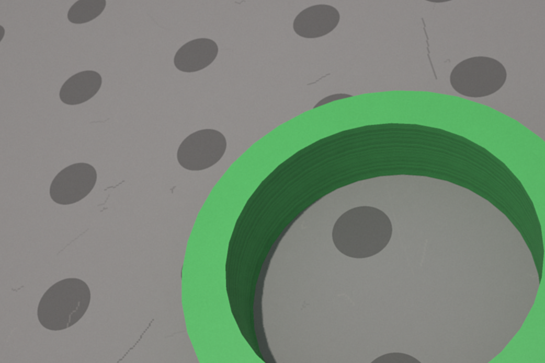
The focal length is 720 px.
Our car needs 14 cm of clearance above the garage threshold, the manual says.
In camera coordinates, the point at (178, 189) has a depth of 23 cm.
